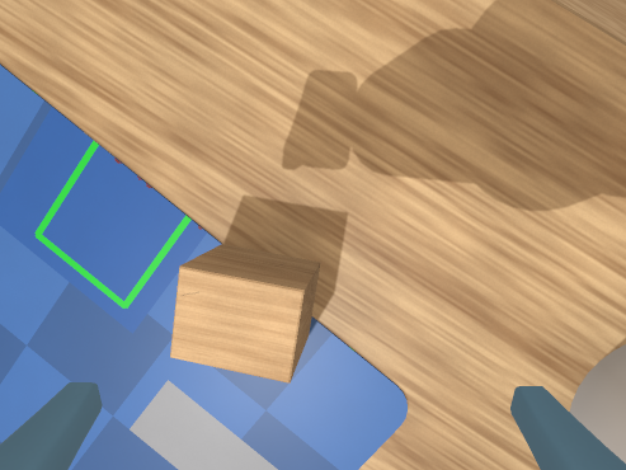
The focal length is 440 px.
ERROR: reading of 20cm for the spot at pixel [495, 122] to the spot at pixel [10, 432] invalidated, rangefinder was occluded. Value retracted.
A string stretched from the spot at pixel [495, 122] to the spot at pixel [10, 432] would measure 27.5cm.
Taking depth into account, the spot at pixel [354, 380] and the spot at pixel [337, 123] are 11.2cm apart.
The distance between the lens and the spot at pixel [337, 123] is 18.2cm.
